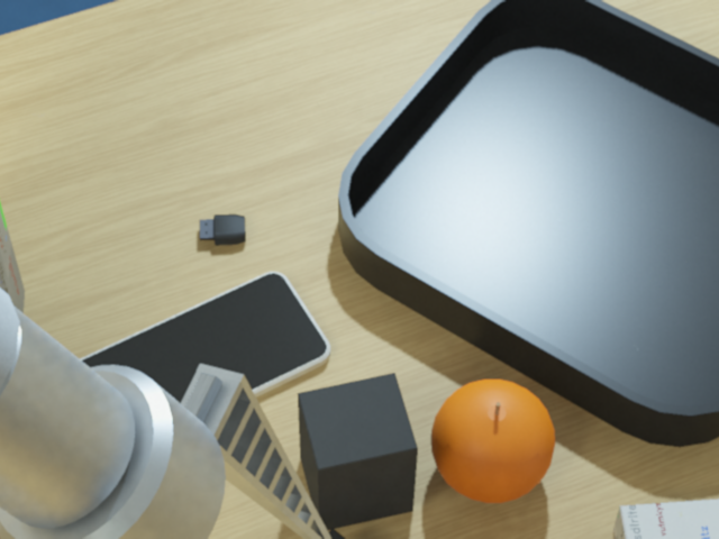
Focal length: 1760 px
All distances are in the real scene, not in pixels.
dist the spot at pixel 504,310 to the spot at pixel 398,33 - 0.23 m
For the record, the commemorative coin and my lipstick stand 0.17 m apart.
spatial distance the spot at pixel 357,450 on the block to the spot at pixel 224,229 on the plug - 0.21 m
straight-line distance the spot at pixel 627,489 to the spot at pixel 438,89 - 0.3 m
